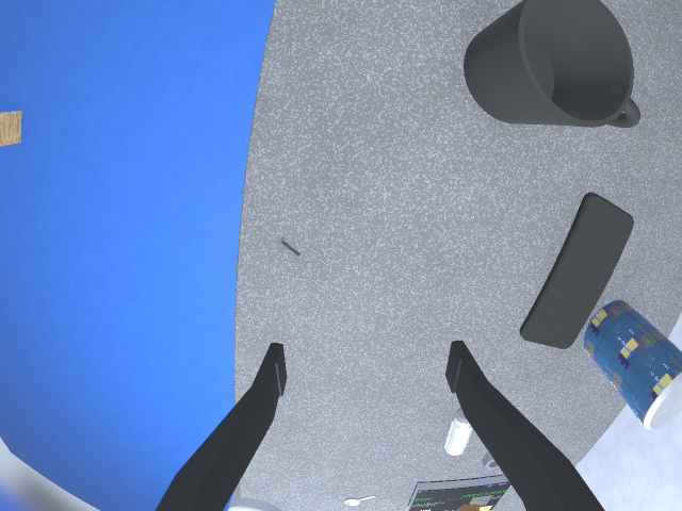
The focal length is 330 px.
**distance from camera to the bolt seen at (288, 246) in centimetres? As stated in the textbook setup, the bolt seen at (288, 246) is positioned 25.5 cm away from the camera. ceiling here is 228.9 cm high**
25.5 cm

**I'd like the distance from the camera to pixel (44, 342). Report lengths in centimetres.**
152.6 cm

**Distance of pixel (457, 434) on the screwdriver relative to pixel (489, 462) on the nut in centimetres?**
10.2 cm

